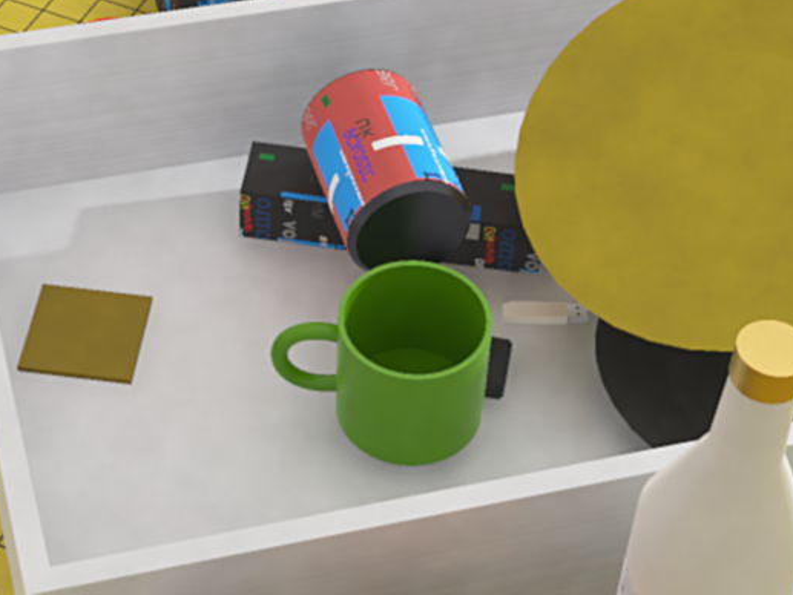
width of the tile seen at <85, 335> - 6.6 cm
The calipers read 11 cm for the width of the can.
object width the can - 11 cm
